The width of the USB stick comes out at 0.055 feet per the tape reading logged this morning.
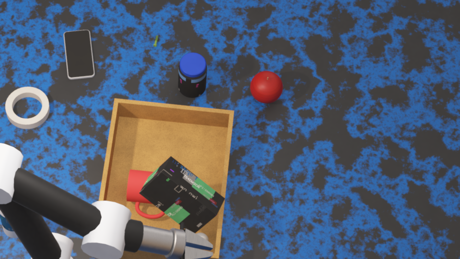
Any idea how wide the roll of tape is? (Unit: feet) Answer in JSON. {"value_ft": 0.4}
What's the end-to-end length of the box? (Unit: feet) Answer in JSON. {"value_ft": 0.6}
